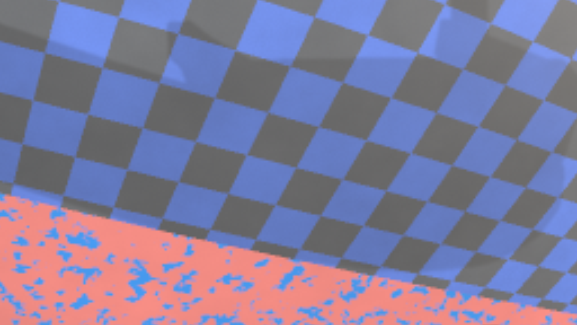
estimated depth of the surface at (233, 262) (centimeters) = 38.7
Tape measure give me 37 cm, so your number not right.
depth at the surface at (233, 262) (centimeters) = 37
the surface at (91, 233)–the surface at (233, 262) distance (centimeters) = 7.6
